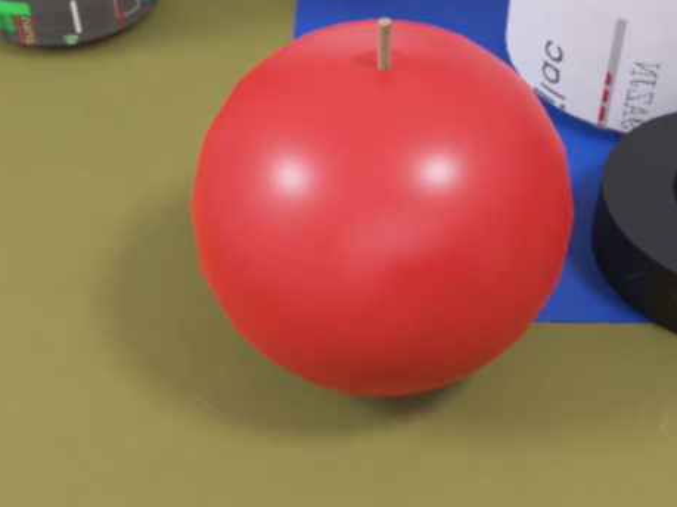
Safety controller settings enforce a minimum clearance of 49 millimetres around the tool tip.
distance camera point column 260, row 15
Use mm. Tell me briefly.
Point column 260, row 15 sits about 364 mm away.

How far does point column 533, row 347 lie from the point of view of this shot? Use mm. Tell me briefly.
That's 267 mm.

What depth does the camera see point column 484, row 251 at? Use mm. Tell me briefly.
Roughly 211 mm from the viewpoint.

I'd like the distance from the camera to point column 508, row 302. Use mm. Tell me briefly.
Looks like 219 mm.

